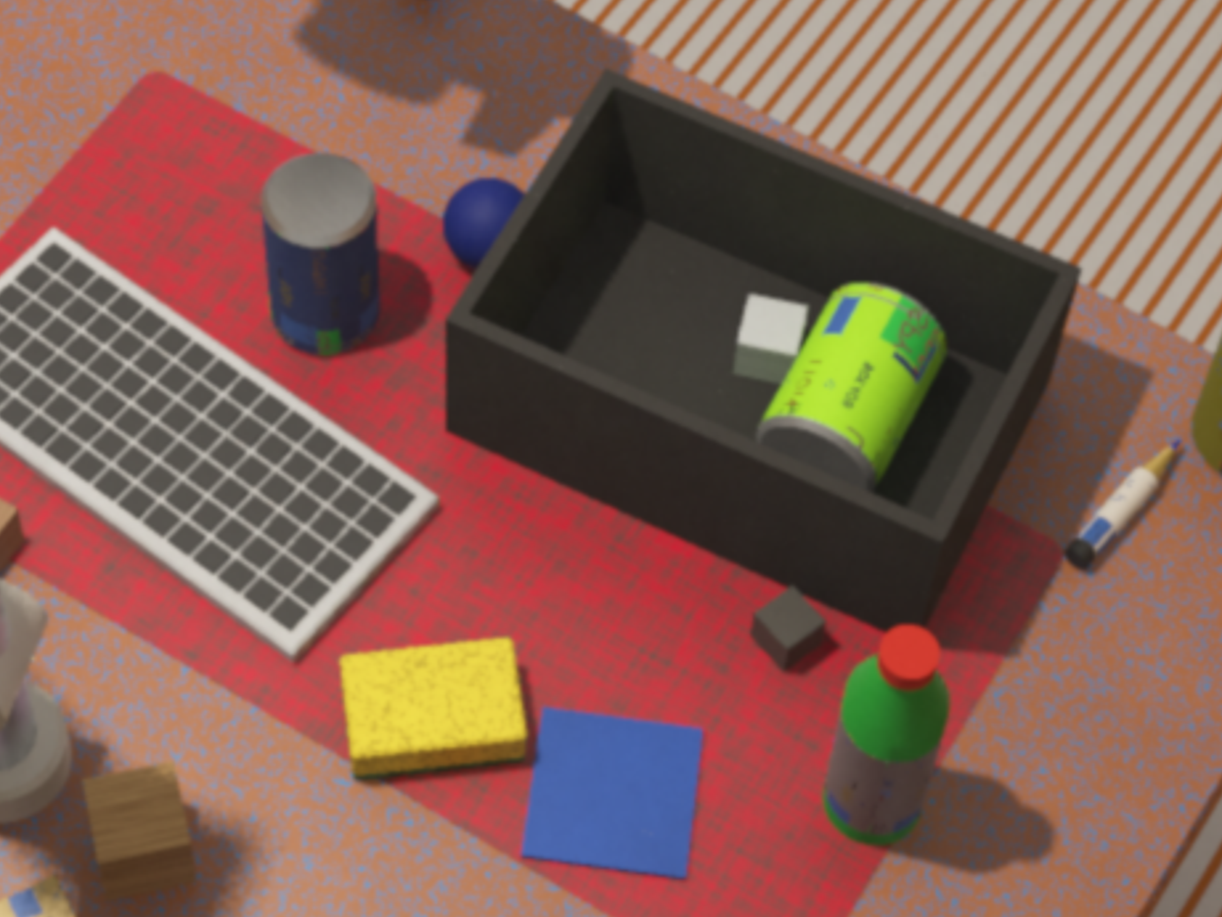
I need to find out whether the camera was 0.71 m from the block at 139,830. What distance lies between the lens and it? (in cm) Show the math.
Real size: about 4.8 cm
Opposite edges: (93, 840), (184, 822)
Apparent size = sqrt((184 - 93)^2 + (840 - 822)^2) = 93 px
Focal length: about 3230 px
Distance from the camera = focal length * real size / apparent size = 3230 * 4.8 / 93 = 166.7 cm
